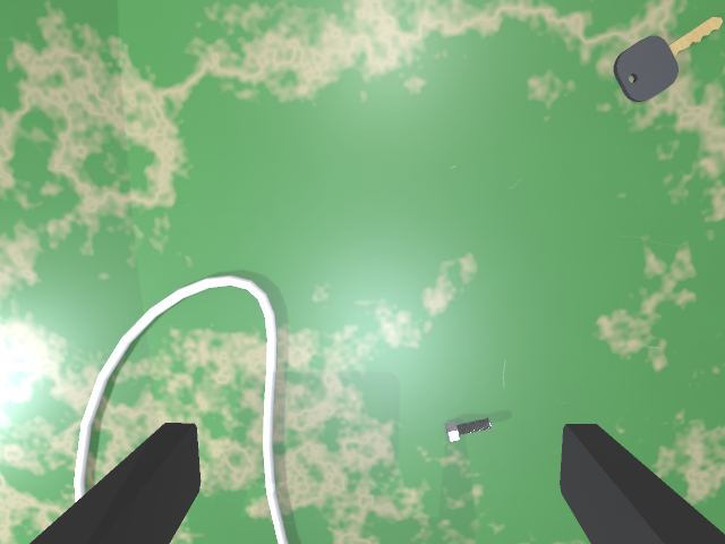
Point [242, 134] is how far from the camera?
Close to 233 millimetres.

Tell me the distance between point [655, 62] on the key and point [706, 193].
Around 68 millimetres, point to point.

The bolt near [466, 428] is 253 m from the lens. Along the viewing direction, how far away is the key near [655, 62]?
Somewhere near 224 millimetres.

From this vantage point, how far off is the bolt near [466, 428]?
253 m can't be right. It looks like about 253 millimetres.

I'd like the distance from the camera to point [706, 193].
Around 237 millimetres.

